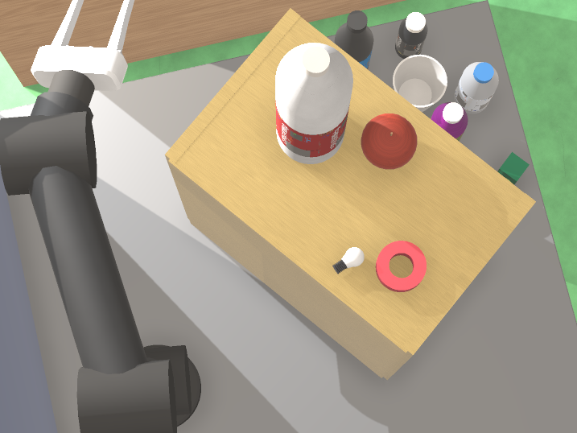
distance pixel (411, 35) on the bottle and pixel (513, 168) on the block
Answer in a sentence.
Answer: In the real scene, pixel (411, 35) on the bottle and pixel (513, 168) on the block are separated by 27 centimetres, point to point.
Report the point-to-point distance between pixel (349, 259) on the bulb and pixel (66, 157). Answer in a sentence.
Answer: The 3D distance between pixel (349, 259) on the bulb and pixel (66, 157) comes to 38 centimetres.
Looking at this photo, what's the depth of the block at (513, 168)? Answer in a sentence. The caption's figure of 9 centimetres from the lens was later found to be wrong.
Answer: Along the camera's viewing axis, the block at (513, 168) is 222 centimetres out.
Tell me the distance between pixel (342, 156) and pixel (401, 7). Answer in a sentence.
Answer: The vector from pixel (342, 156) to pixel (401, 7) has a length of 130 centimetres.
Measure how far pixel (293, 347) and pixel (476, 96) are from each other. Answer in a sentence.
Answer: The direct distance between pixel (293, 347) and pixel (476, 96) works out to 49 centimetres.
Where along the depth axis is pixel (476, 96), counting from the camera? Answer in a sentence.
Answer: The distance from the camera to pixel (476, 96) is 217 centimetres.
